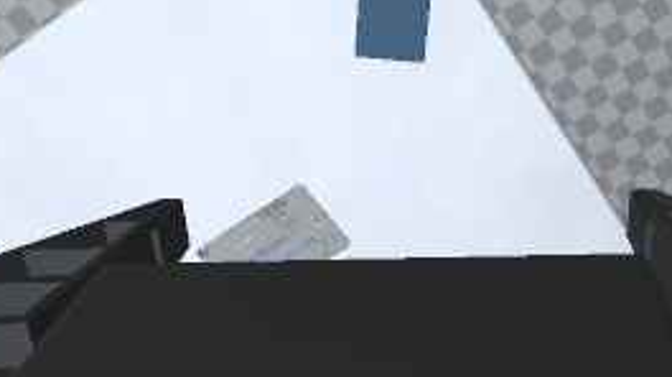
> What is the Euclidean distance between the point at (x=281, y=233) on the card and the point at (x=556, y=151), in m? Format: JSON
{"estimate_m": 0.183}
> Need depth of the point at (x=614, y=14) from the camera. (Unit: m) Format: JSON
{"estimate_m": 1.075}
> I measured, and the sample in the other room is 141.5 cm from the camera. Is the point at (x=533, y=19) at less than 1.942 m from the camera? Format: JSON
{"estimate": true}
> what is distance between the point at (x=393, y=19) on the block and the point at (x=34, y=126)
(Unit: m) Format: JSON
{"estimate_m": 0.23}
